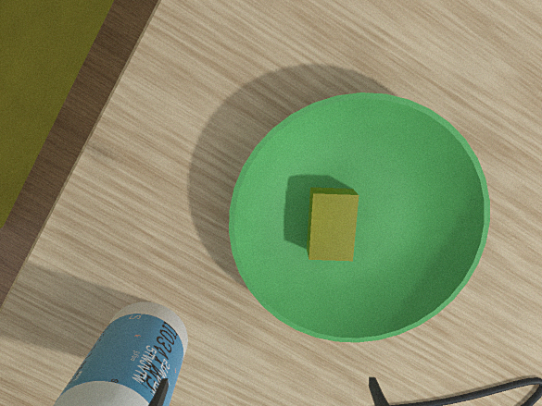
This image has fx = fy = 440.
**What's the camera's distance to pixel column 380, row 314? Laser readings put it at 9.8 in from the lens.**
That's given as 9.8 in.

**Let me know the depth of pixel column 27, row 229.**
46.2 in.

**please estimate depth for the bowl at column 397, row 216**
The depth is 9.8 in.

